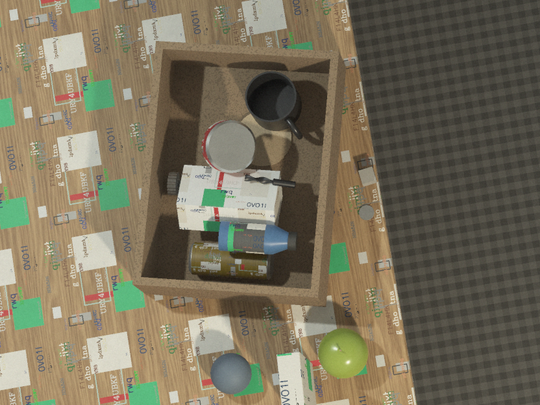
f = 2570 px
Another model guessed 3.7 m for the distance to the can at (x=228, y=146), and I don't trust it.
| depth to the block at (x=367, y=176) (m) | 4.2 |
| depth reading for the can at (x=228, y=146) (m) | 4.13 |
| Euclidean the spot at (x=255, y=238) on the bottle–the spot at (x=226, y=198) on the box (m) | 0.08 |
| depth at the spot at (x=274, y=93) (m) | 4.25 |
